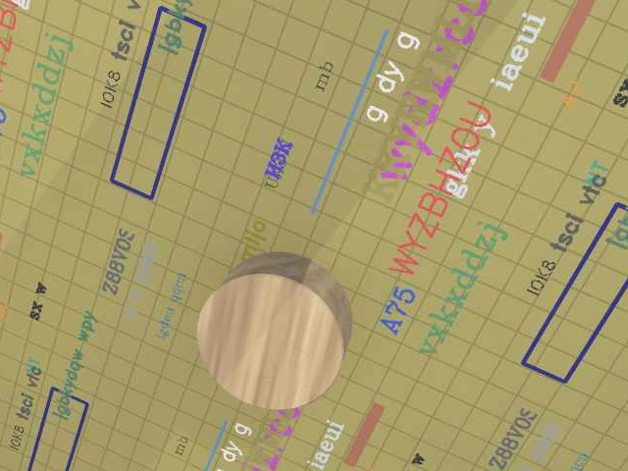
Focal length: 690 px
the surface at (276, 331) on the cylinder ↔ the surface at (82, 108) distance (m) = 0.097
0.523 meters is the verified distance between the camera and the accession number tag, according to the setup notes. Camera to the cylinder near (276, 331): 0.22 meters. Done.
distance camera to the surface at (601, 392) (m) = 0.229
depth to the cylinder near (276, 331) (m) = 0.22
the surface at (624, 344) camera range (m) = 0.222
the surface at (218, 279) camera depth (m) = 0.242
